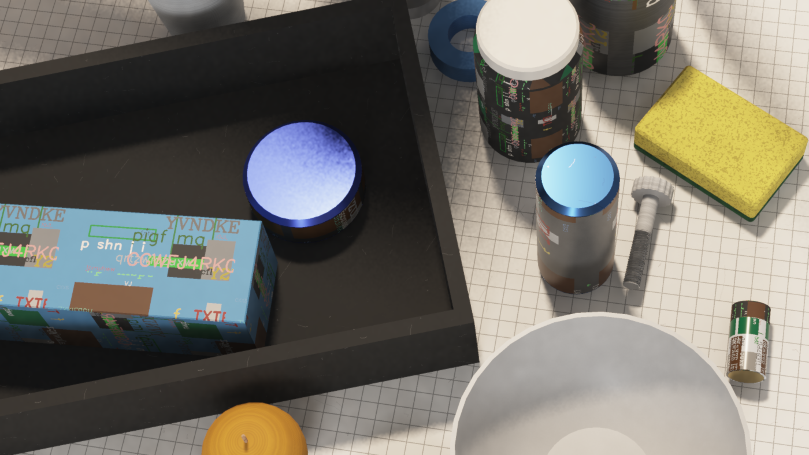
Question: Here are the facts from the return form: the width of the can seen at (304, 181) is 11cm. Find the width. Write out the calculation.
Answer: True span ≈ 11.0 cm (given)
No estimate is needed, so the answer is 11.0 cm.
